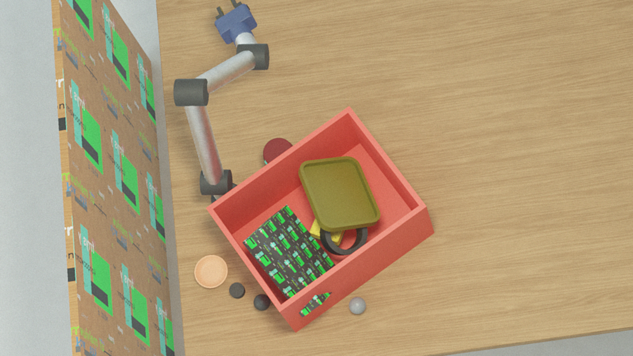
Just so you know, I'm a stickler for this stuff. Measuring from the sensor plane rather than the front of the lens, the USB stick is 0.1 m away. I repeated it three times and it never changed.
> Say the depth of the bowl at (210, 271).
Approximately 3.84 m.
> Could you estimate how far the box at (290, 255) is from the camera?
Approximately 3.64 m.
